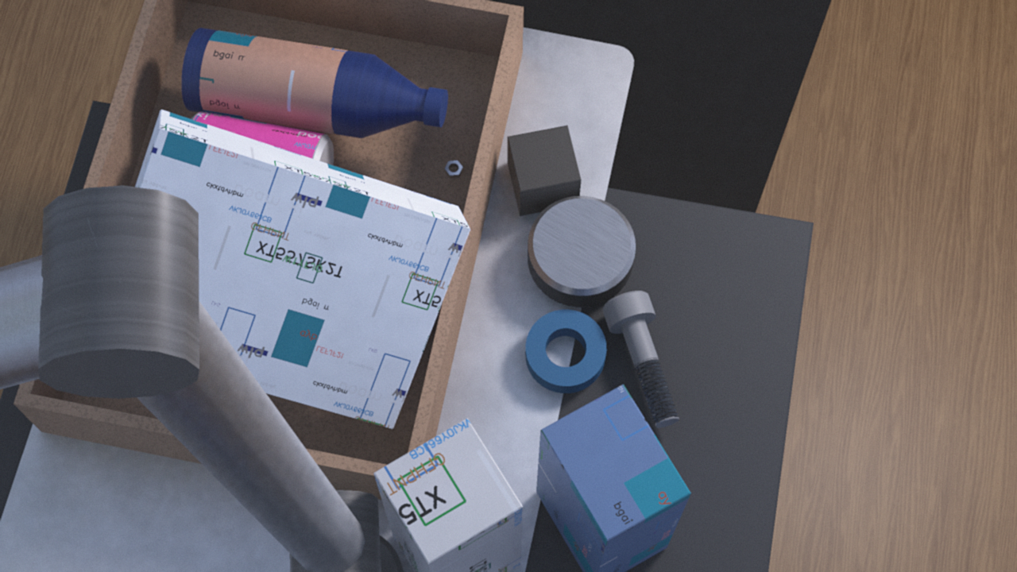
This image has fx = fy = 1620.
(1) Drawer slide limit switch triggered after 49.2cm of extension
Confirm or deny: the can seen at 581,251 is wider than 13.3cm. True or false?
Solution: false
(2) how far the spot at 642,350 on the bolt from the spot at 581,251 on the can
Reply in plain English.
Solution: 9.2cm or so.
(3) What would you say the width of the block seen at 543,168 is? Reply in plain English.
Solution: About 5.3cm.
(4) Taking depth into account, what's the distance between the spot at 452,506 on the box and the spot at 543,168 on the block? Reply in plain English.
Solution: 34cm
